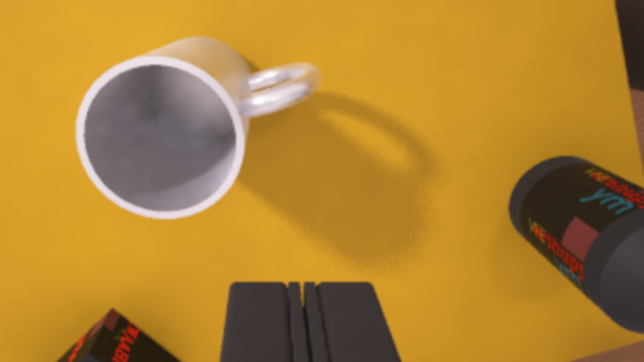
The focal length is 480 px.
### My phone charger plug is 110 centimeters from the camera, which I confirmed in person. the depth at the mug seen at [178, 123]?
28.6 centimeters.

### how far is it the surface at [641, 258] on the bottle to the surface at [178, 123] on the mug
24.3 centimeters.

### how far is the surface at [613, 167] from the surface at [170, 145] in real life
27.5 centimeters.

